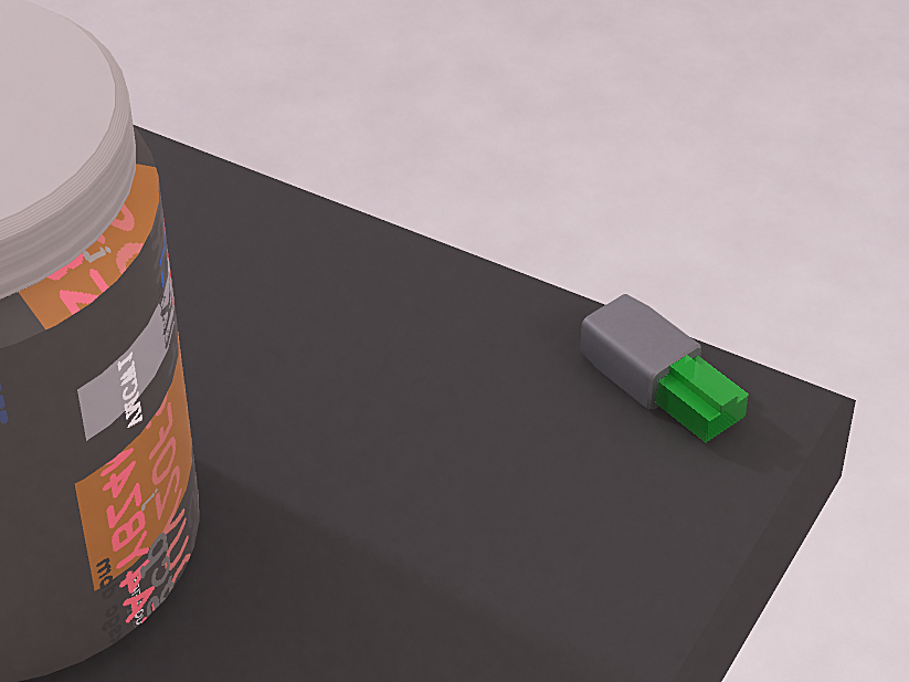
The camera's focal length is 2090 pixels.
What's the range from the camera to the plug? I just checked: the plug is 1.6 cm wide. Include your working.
Actual span = 1.6 cm (your figure)
Opposite edges: (637, 401), (689, 336)
Apparent span = √((689 − 637)² + (401 − 336)²) = 83 px
Depth = focal length × actual span / apparent span = 2090 × 1.6 / 83 = 40.3 cm
